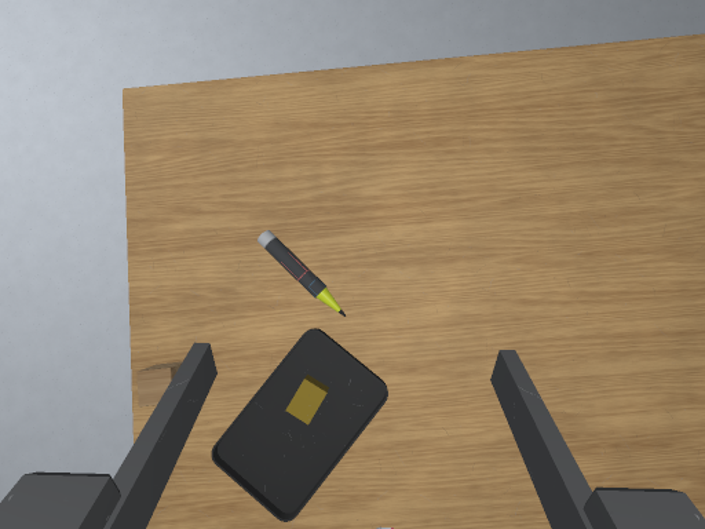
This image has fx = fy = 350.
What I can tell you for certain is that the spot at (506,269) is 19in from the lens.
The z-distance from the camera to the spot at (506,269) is 19in.
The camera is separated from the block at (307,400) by 18in.
